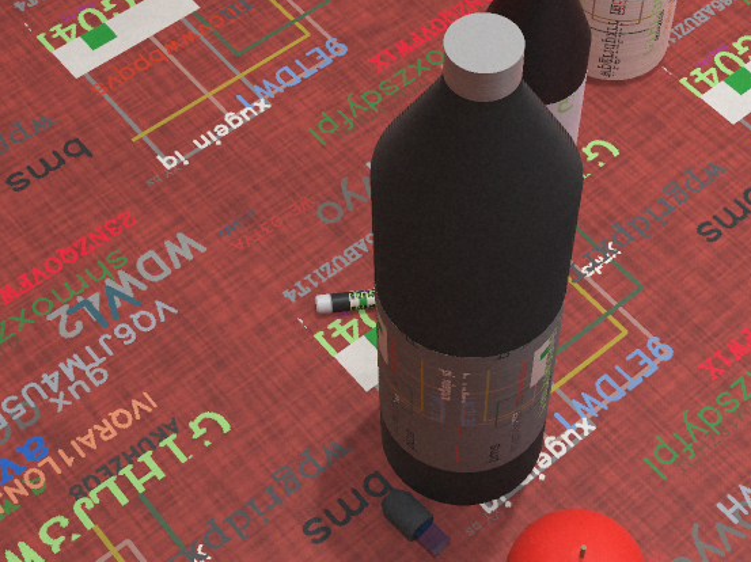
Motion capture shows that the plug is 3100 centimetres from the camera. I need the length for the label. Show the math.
3100 centimetres can't be right, so I'll go by the picture.
Distance ≈ 75.4 cm
Endpoints: (387, 495), (443, 550)
Size in pixels = sqrt((443 - 387)^2 + (550 - 495)^2) = 78 px
Focal length ≈ 1470 px
True size = distance * size in pixels / focal length = 75.4 * 78 / 1470 = 4.0 cm
